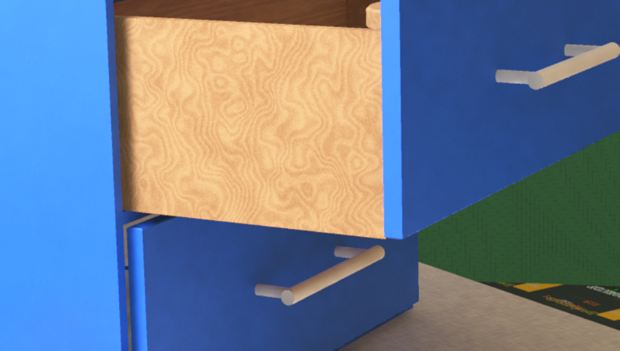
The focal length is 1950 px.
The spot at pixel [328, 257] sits 145.6 centimeters from the camera.
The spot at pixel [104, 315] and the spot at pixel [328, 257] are 25.9 centimeters apart.
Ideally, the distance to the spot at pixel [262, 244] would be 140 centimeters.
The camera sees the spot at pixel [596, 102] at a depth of 140.4 centimeters.
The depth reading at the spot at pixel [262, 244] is 136.8 centimeters.
